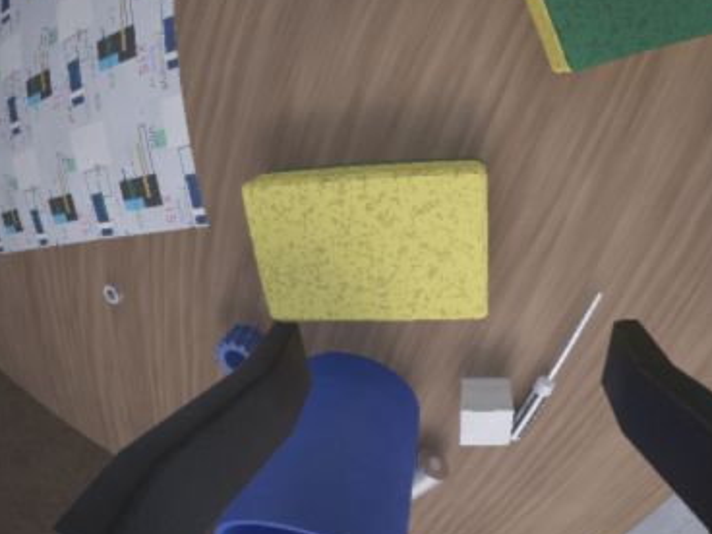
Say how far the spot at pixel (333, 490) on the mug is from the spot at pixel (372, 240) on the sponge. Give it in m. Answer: 0.108 m.
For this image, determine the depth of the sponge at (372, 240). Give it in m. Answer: 0.18 m.
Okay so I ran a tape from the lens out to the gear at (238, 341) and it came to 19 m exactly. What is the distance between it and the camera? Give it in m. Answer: Roughly 0.238 m. The 19 m figure must have the wrong number or unit.
